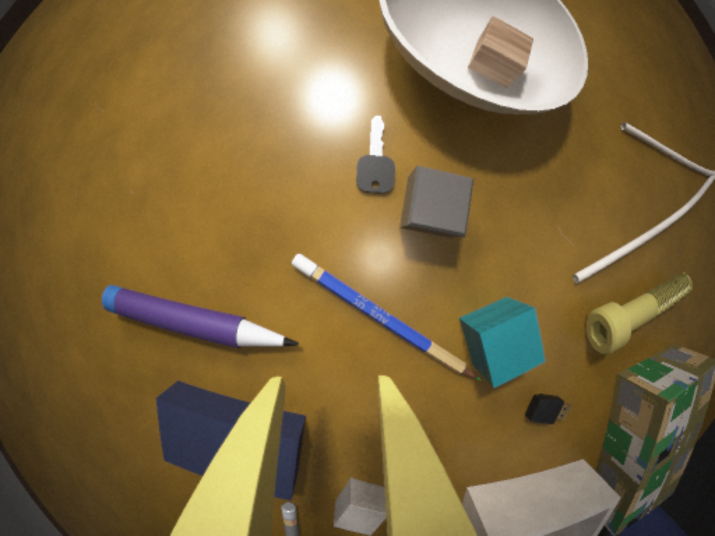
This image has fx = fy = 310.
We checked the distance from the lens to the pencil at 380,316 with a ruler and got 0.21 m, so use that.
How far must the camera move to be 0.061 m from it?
0.149 m
